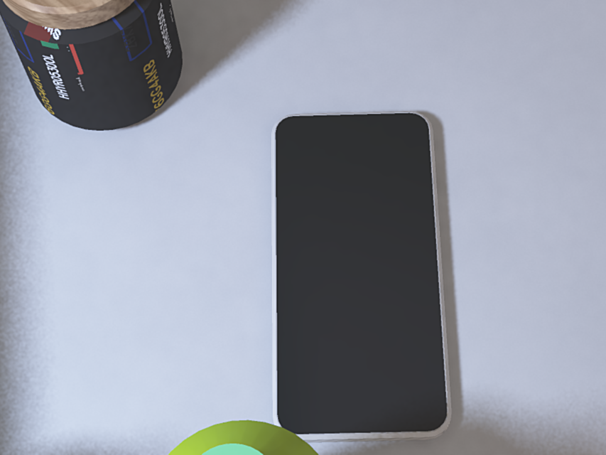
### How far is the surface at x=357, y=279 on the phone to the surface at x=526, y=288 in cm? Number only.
7.7

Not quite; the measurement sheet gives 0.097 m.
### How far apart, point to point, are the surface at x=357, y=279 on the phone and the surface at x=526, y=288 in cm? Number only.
9.7

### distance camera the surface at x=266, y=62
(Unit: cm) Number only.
76.4

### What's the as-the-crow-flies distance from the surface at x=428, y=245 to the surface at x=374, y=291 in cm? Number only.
4.2

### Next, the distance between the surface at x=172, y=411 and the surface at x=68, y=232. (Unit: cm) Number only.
12.7

